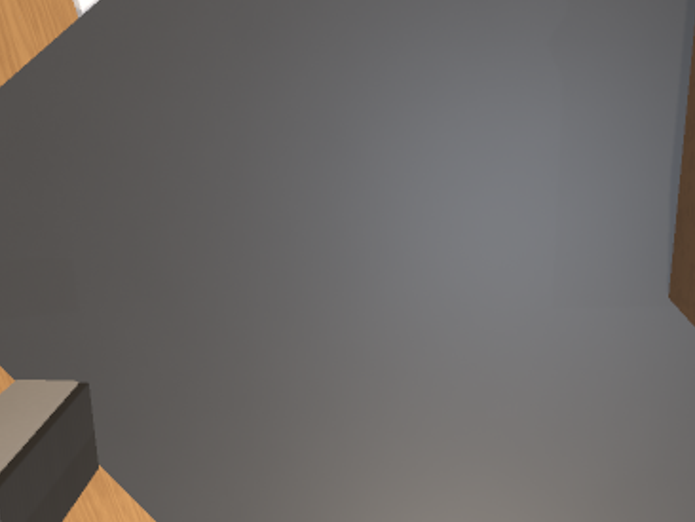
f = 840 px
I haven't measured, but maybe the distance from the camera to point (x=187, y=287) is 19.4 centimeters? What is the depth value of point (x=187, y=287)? 22.4 centimeters
